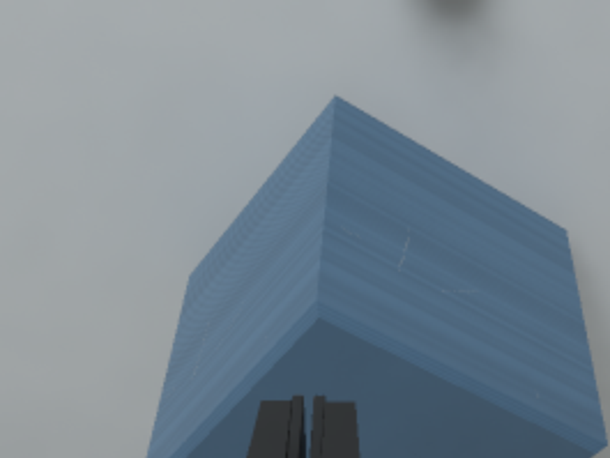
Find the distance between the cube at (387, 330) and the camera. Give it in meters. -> 0.155 metres
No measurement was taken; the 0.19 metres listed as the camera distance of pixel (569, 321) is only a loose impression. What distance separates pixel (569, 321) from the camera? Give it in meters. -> 0.186 metres
